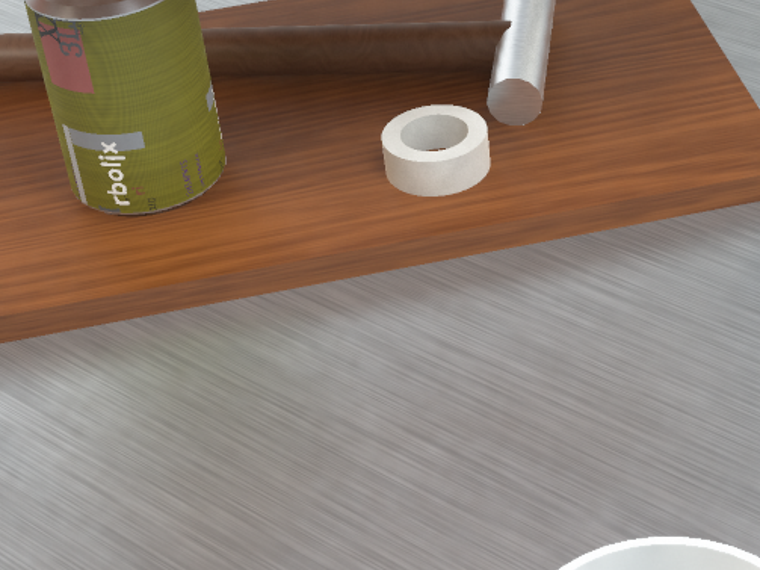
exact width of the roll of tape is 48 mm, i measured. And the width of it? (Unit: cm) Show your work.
Physical size = 4.8 cm (from the question)
Answer: 4.8 cm
